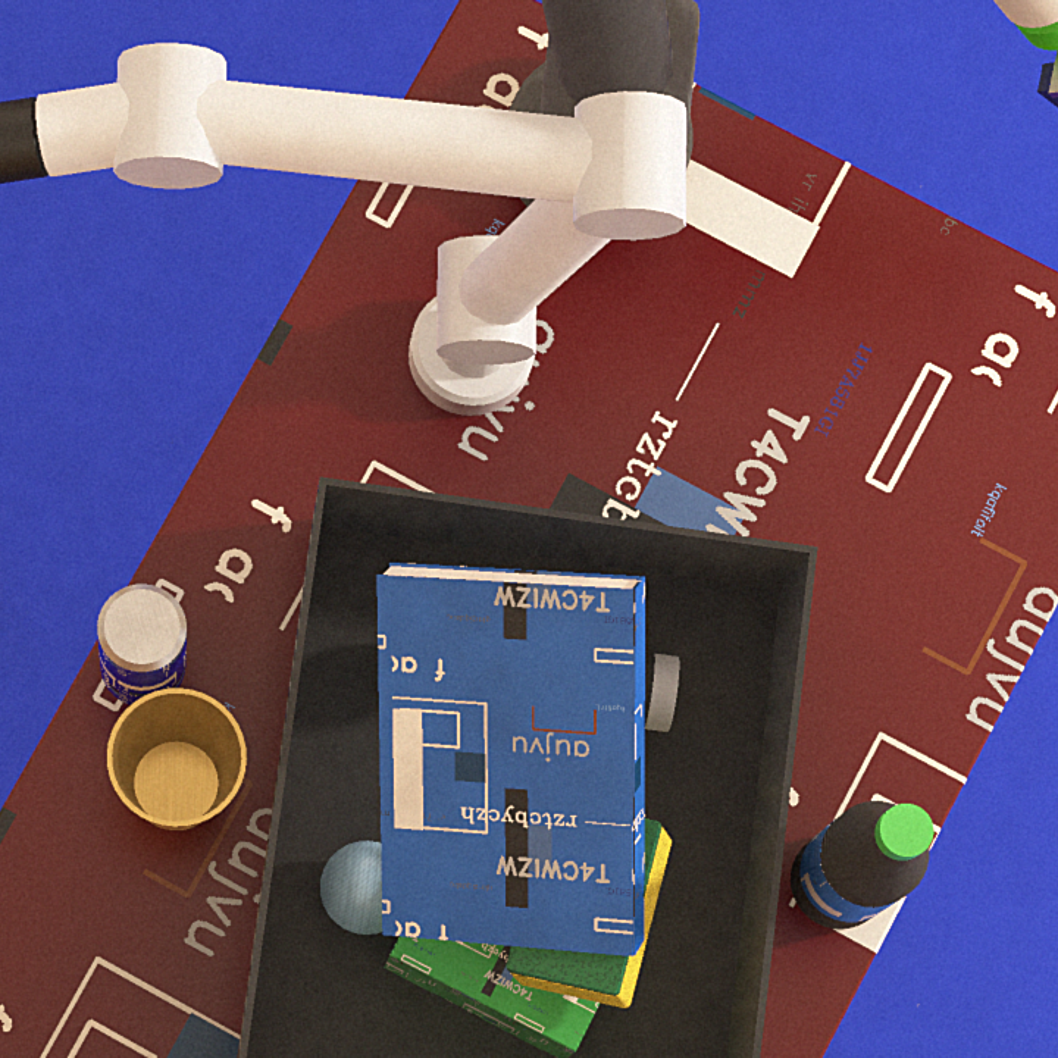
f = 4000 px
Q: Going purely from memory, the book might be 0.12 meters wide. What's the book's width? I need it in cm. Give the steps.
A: Distance from the camera ~ 231.4 cm
Endpoints: (379, 759), (644, 759)
Size in pixels = 644 - 379 = 265 px
Physical size = distance from the camera * size in pixels / focal length = 231.4 * 265 / 4000 = 15.3 cm
